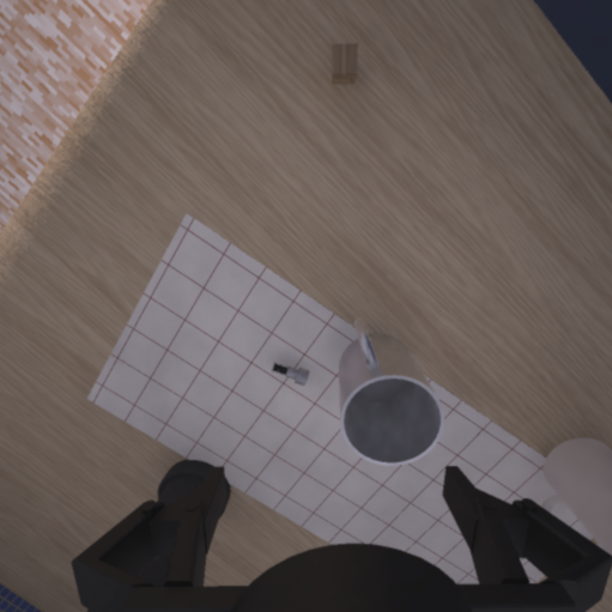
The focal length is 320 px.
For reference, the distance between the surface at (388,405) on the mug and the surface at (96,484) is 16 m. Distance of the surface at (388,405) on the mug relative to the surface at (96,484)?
16 m can't be right. It looks like about 16.2 inches.

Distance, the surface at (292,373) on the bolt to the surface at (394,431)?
About 4.9 inches.

